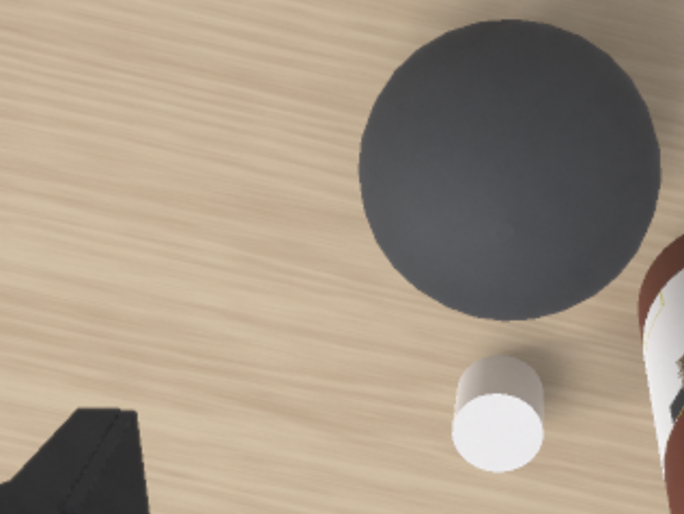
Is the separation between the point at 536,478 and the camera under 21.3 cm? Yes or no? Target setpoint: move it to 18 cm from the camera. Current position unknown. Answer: no
